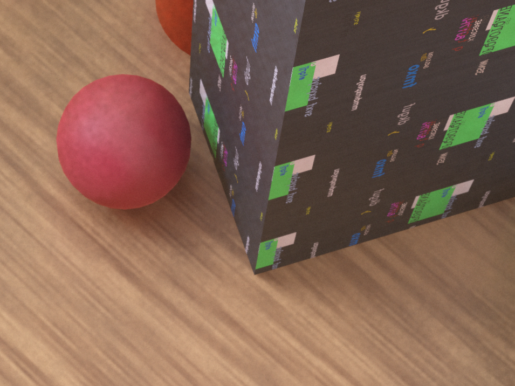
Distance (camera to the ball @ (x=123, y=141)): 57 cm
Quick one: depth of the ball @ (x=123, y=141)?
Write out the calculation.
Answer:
Depth = 57.0 cm (your figure)
Answer: 57.0 cm
